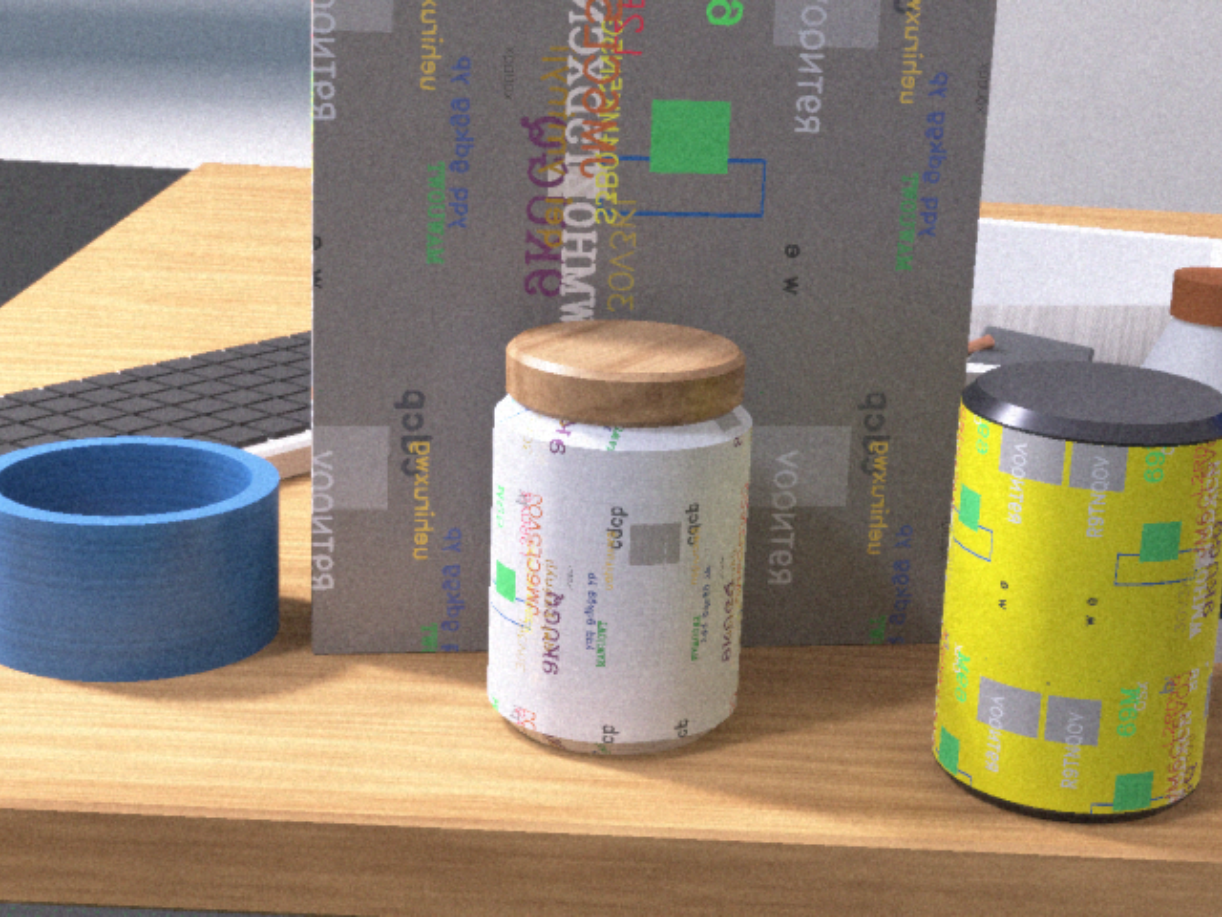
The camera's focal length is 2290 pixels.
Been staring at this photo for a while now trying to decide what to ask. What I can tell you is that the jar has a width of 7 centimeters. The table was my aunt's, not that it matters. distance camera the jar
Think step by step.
Real size ~ 7.0 cm (from the question)
Edge pixels: (491, 530), (744, 543)
Apparent size = sqrt((744 - 491)**2 + (543 - 530)**2) = 253 px
Distance = focal length * real size / apparent size = 2290 * 7.0 / 253 = 63.4 cm
